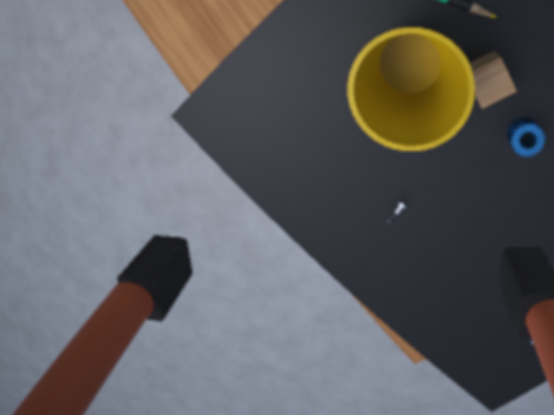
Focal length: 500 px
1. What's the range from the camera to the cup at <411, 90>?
0.341 metres
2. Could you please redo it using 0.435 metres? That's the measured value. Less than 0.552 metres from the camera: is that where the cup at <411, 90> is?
yes
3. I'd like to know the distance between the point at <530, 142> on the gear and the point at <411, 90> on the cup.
0.125 metres
